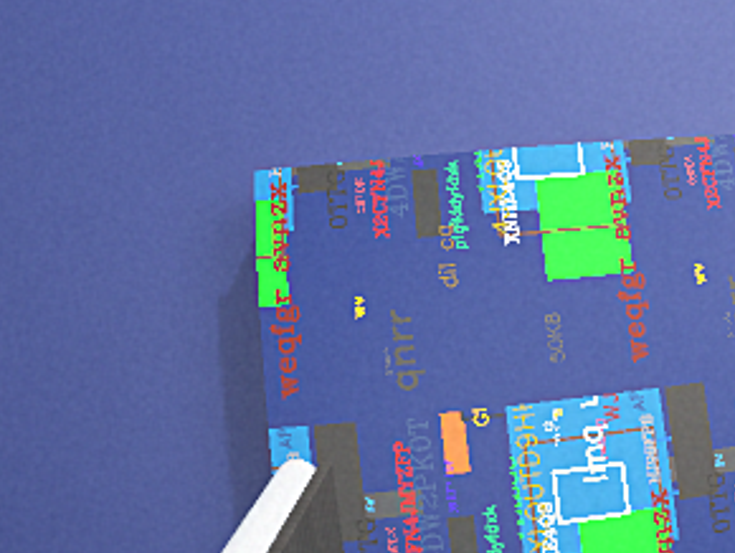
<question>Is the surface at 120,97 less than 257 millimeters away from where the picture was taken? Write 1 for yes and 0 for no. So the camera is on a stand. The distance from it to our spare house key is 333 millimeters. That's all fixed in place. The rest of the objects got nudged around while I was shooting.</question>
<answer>0</answer>
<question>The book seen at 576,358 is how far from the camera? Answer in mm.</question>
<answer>Seen from the camera, the book seen at 576,358 lies at a depth of 254 millimeters.</answer>
